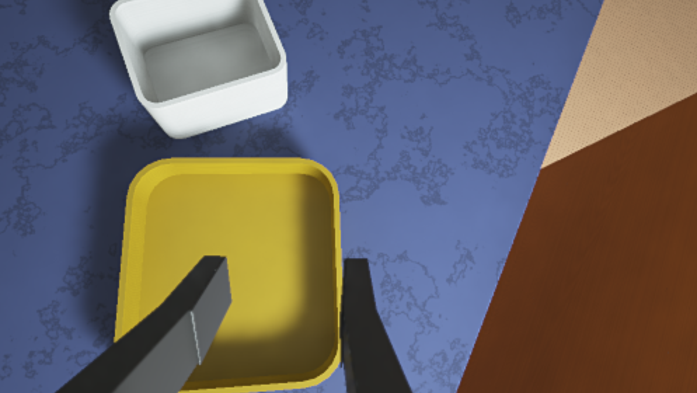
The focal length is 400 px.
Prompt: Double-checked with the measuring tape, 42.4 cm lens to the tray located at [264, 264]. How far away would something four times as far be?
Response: 169.6 cm

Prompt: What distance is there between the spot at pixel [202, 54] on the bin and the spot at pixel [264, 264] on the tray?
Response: ~25.7 cm

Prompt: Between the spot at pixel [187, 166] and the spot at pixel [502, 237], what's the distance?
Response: ~36 cm

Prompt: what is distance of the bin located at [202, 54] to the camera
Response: ~46.8 cm

